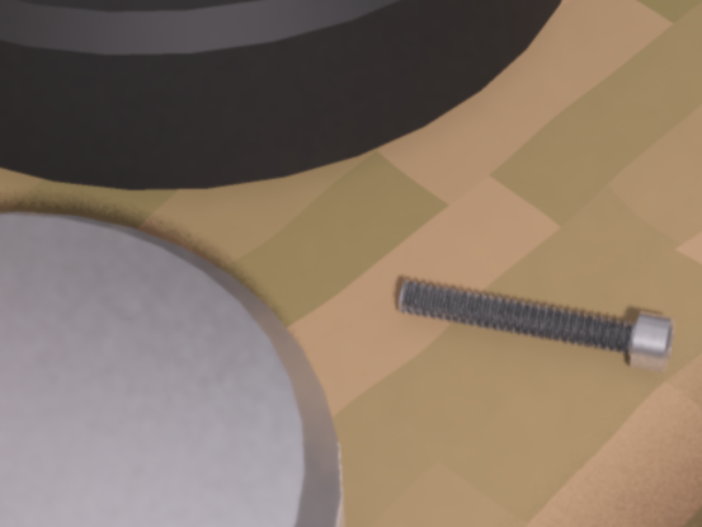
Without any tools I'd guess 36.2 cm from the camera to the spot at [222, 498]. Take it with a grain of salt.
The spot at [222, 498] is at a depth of 25.6 cm.
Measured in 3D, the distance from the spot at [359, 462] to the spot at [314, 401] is 3.6 cm.
